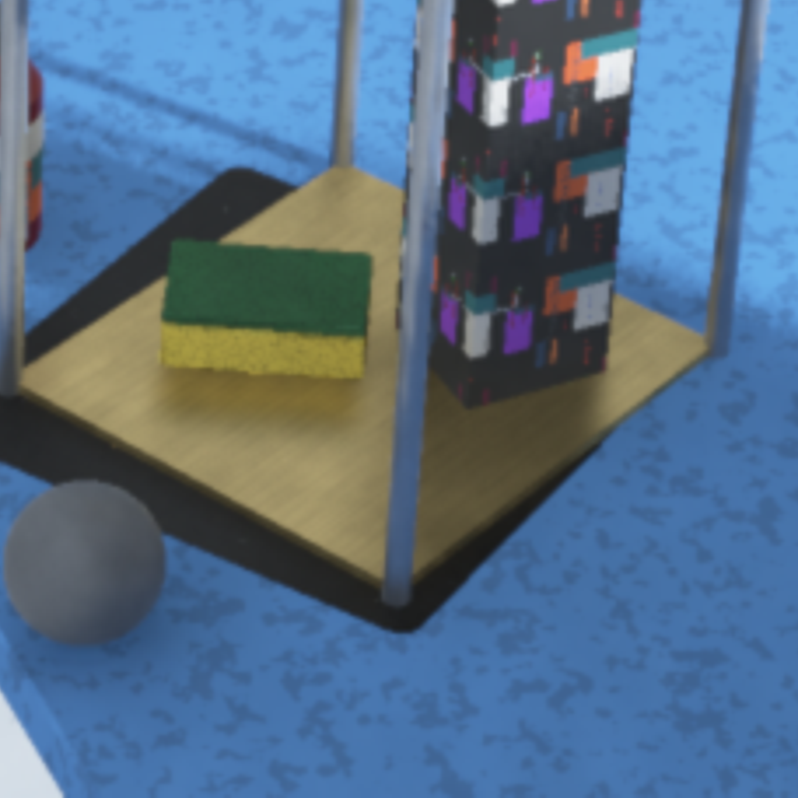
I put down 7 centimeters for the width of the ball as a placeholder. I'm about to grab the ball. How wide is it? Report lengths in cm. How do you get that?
Depth ≈ 187.6 cm
Edges: (5, 563), (166, 563)
Size in pixels = 166 - 5 = 161 px
Focal length ≈ 4660 px
Actual size = depth · size in pixels / focal length = 187.6 · 161 / 4660 = 6.5 cm
